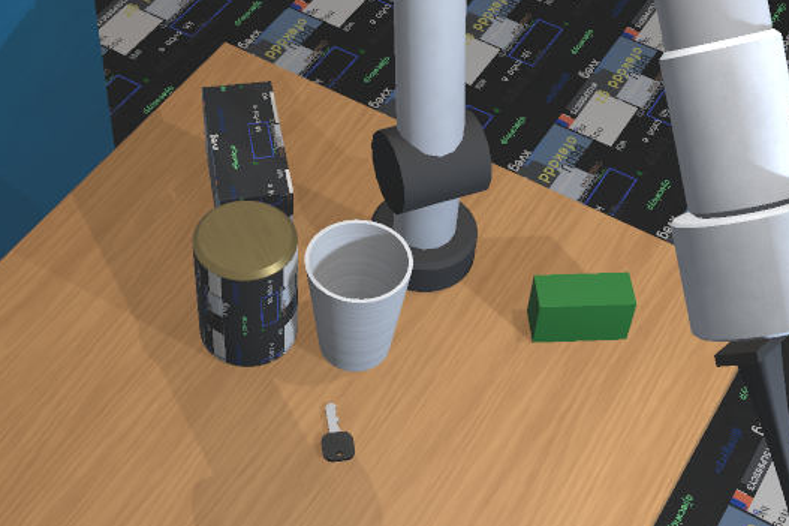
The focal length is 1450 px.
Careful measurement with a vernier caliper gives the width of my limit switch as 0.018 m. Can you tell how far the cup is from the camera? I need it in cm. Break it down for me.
True span ~ 6.7 cm
Edge pixels: (309, 281), (400, 307)
Span in the image = sqrt((400 - 309)**2 + (307 - 281)**2) = 95 px
Depth = focal length * true span / span in the image = 1450 * 6.7 / 95 = 102.3 cm
